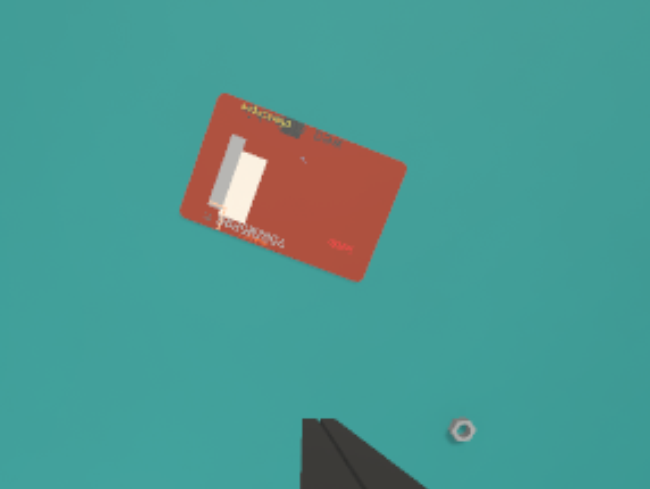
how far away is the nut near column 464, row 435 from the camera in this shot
27.1 centimetres
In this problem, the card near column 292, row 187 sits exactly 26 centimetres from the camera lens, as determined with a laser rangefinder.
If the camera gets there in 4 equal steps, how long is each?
6.5 centimetres
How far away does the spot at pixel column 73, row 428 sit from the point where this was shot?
24.3 centimetres
